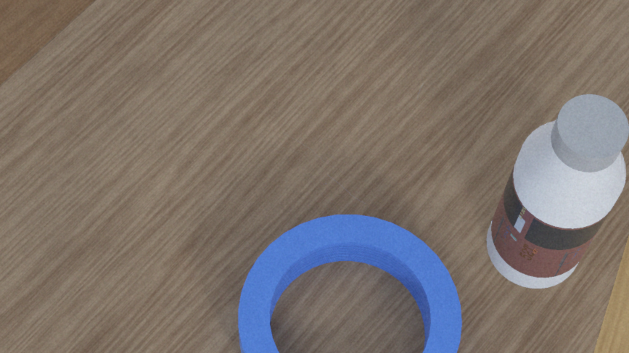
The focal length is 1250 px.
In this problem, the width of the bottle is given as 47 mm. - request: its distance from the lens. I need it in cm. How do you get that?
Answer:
Physical size ≈ 4.7 cm (from the question)
Edge pixels: (515, 164), (606, 217)
Apparent size = √((606 − 515)² + (217 − 164)²) = 105 px
Depth = focal length × physical size / apparent size = 1250 × 4.7 / 105 = 56.0 cm
